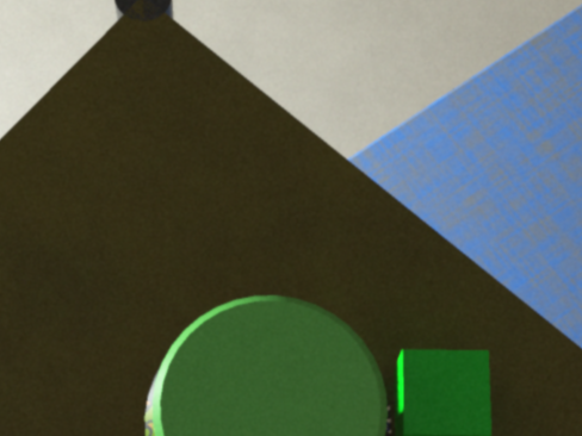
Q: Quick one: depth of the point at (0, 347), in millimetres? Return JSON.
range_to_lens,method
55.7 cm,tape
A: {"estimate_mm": 557}
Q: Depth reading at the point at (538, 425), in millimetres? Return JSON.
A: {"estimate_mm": 555}
